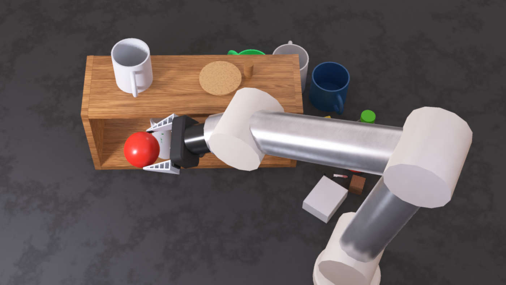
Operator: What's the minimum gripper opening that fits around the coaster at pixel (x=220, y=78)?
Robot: 0.09 metres
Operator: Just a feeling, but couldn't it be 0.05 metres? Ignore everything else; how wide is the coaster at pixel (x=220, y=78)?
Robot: 0.09 metres
